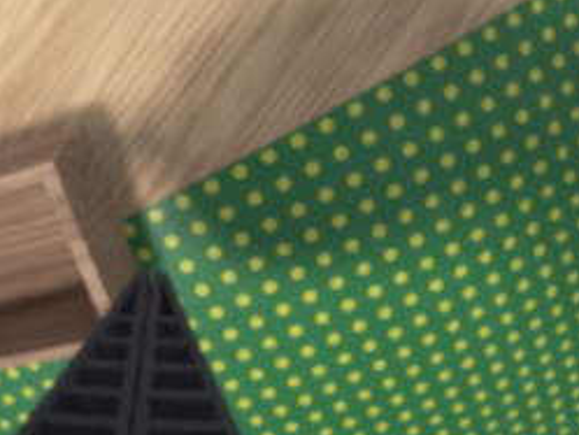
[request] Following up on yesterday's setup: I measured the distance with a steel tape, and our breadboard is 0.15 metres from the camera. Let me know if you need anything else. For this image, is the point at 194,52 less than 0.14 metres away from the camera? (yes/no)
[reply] no
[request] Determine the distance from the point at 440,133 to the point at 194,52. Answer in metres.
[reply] approx. 0.1 metres
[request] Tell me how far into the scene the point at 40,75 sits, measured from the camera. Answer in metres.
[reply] approx. 0.2 metres
